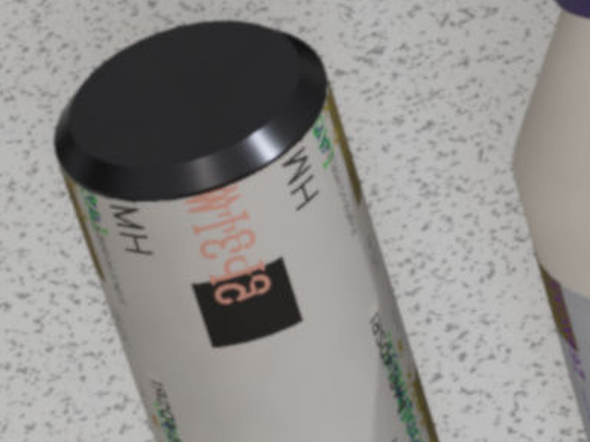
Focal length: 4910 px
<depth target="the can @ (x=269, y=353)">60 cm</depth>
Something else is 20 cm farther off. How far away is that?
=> 80 cm
